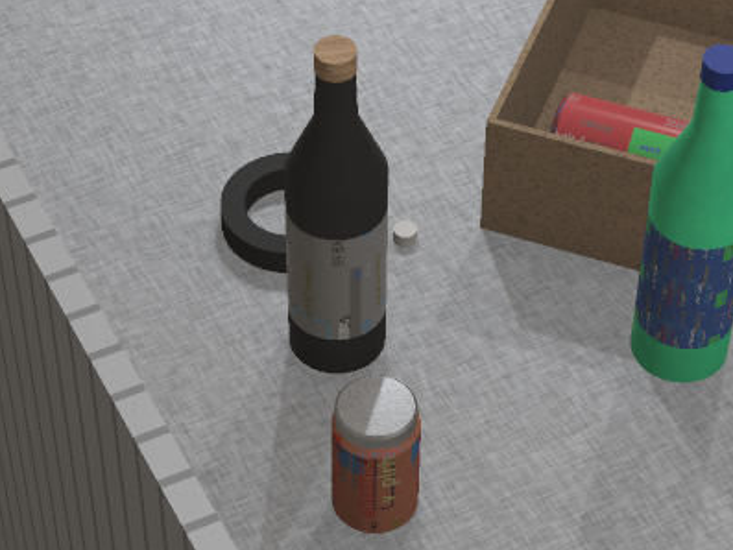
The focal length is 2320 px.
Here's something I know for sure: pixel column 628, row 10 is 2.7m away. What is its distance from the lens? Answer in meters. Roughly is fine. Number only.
2.7
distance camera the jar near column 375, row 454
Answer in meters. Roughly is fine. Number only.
2.1
